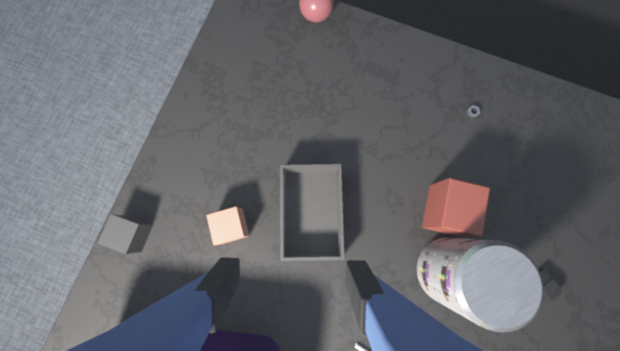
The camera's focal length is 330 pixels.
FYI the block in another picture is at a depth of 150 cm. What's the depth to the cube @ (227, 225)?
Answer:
Approximately 35.7 cm.
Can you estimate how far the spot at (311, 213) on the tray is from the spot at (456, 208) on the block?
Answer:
Approximately 15.8 cm.
